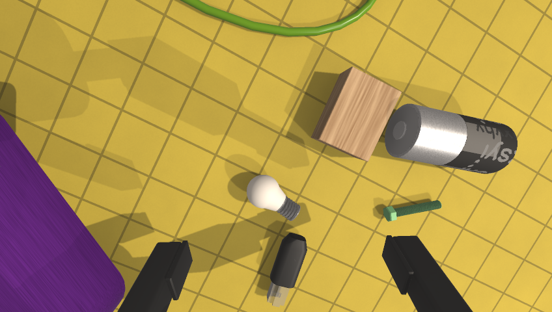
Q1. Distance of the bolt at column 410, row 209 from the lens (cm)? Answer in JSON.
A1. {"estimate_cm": 16}

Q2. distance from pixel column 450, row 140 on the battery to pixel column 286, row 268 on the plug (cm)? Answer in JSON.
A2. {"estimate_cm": 12.2}

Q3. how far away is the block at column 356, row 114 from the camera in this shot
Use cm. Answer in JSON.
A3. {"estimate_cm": 13.5}

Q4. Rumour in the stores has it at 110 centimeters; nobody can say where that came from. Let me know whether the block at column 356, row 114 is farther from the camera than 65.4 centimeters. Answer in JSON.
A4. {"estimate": false}

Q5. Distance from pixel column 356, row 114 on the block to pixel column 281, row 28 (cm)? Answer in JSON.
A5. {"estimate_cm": 6.7}

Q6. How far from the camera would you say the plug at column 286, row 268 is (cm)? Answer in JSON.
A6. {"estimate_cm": 15.1}

